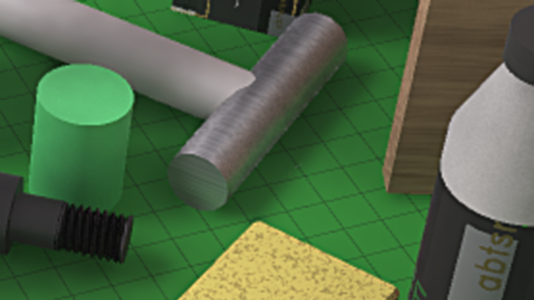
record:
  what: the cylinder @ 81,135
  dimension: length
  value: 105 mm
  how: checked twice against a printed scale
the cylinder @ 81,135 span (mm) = 105
